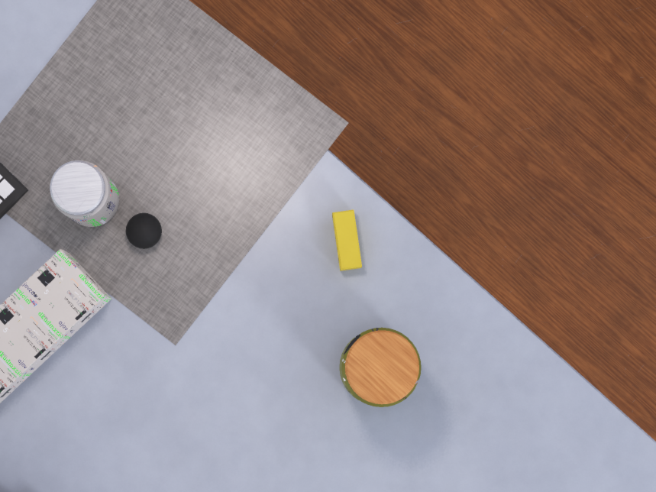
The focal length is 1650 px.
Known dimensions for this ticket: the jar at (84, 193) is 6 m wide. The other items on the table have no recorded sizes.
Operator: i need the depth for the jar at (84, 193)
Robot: Roughly 172 centimetres.
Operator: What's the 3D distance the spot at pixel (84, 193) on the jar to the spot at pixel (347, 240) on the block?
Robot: Just about 30 centimetres.
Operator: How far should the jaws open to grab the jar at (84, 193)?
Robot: About 6 centimetres, going by the photo. Is 6 m a typo?
